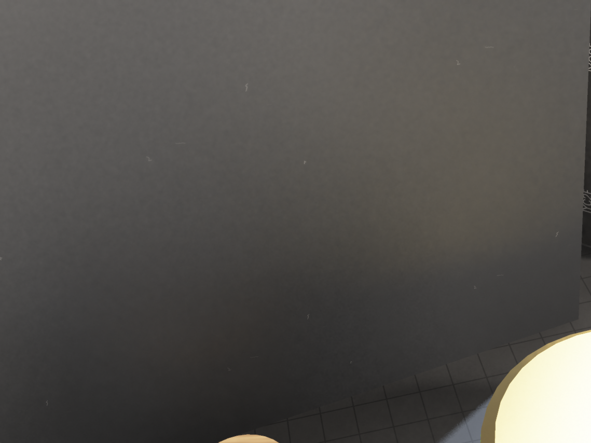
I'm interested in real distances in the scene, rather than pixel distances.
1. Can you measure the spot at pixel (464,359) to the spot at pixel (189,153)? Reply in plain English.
That's roughly 13.1cm.
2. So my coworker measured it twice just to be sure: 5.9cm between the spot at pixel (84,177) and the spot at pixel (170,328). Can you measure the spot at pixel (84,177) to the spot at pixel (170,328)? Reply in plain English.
It comes to 5.9cm.
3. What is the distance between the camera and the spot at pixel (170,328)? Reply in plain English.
It's 24.2cm away.
